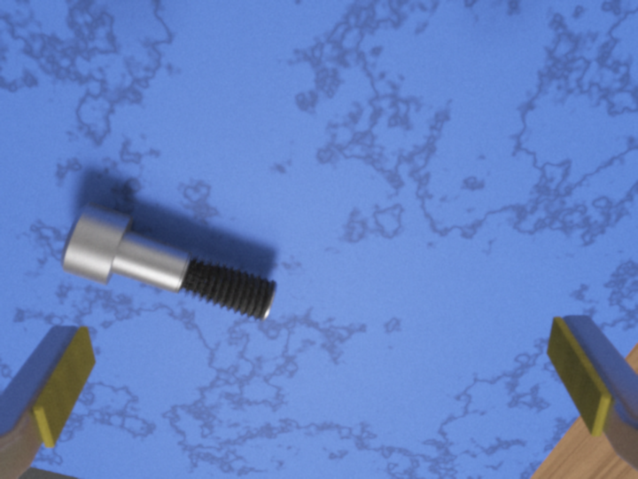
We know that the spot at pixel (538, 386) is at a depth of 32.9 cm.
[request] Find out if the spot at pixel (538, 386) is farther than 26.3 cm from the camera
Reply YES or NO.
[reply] YES.
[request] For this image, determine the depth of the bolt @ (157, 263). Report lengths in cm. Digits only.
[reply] 25.8
